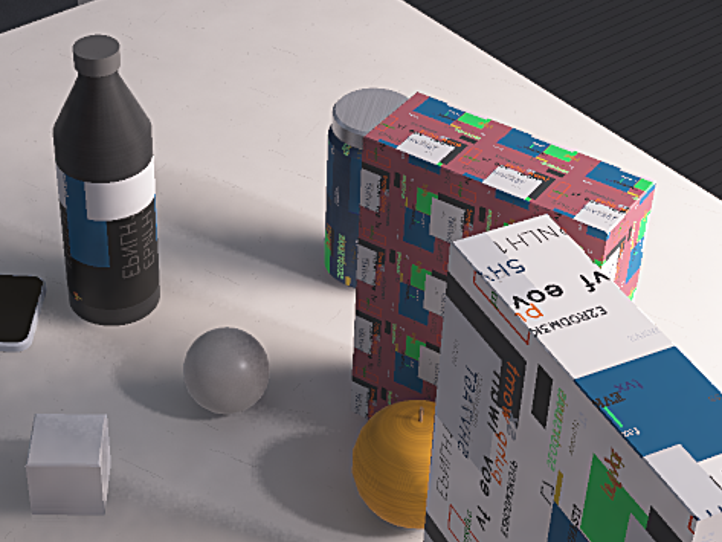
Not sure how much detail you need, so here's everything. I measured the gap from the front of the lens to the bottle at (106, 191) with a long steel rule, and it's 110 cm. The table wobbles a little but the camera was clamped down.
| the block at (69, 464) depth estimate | 100 cm. |
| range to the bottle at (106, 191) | 110 cm. |
